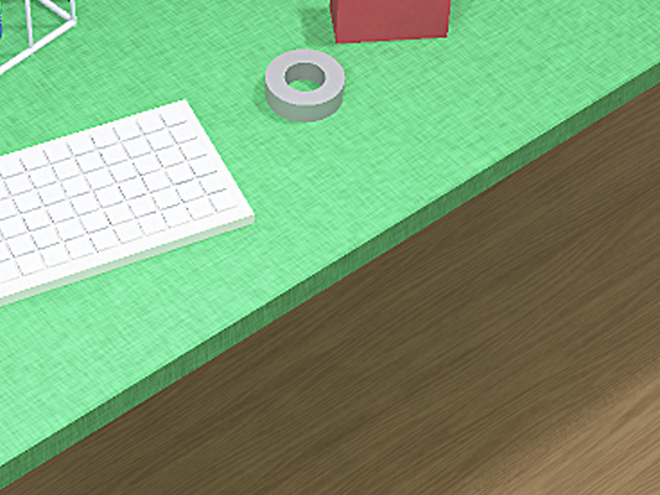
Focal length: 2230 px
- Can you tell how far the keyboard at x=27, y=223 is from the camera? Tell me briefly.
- 1.62 m or so.
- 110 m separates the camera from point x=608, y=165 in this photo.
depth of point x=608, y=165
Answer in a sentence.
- 110 m can't be right. It looks like about 2.57 m.
